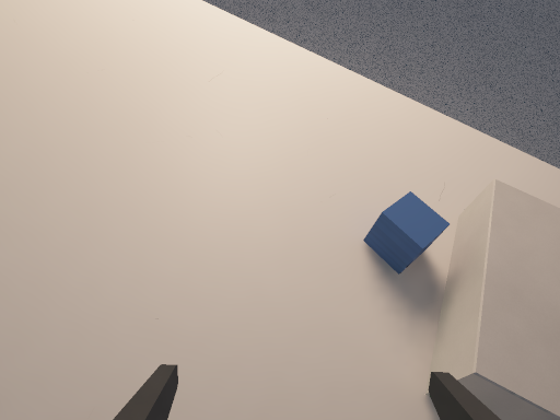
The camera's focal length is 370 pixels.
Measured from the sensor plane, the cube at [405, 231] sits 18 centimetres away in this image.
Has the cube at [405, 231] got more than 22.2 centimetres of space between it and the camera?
no
